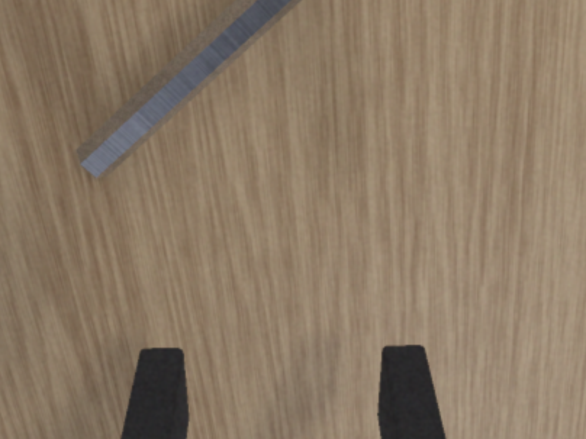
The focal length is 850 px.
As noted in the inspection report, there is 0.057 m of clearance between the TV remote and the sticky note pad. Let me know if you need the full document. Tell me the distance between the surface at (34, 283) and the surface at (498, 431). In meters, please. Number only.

0.115

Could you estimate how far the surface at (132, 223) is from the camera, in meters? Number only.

0.175

